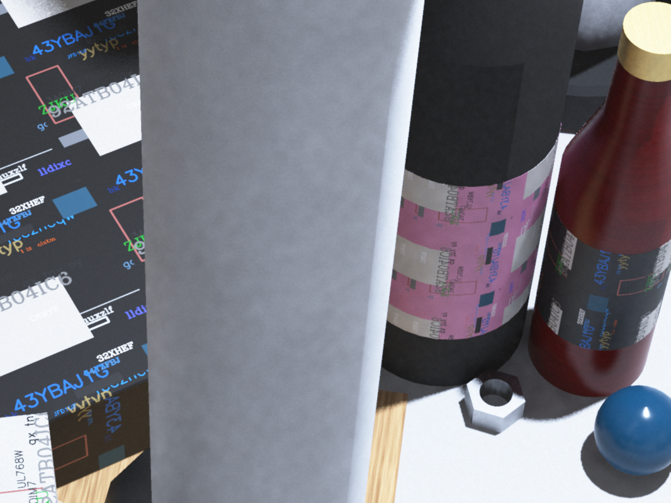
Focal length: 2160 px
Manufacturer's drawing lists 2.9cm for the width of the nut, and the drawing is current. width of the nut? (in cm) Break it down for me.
True span ≈ 2.9 cm (from the question)
So the width is 2.9 cm.
